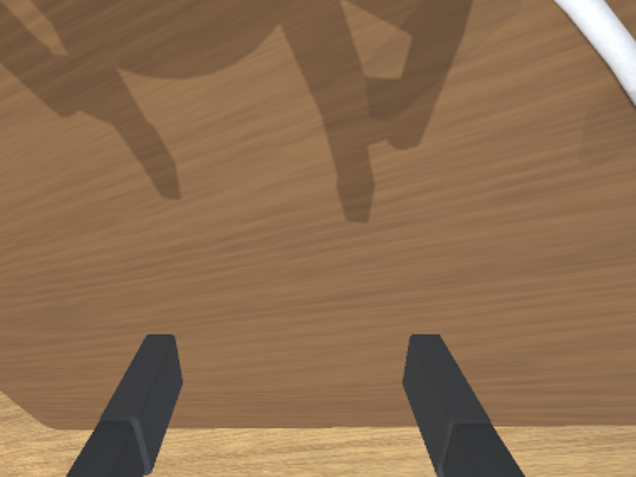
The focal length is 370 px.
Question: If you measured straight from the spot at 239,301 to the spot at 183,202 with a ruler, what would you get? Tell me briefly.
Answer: They're about 4.8 cm apart.

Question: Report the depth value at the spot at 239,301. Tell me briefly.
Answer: Looks like 14.9 cm.

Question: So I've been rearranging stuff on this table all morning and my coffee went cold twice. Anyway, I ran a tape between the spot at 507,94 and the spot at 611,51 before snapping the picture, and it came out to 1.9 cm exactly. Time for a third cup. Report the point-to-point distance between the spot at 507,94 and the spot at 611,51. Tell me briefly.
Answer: I get 1.9 cm.

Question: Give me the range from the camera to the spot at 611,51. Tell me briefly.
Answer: It's 8.5 cm away.

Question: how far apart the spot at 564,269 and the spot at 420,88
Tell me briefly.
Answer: 7.4 cm

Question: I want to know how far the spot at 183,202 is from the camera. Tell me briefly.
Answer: 12.2 cm.

